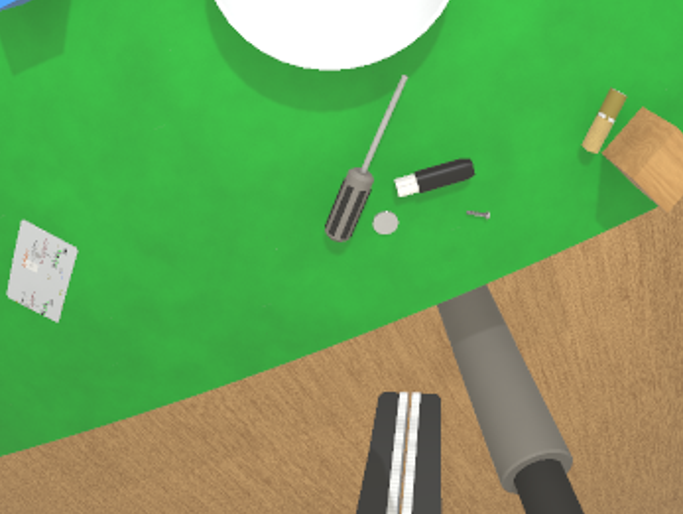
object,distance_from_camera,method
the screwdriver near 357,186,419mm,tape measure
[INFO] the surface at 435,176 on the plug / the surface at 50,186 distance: 333mm.
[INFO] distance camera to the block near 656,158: 379mm.
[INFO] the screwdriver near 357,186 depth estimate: 419mm.
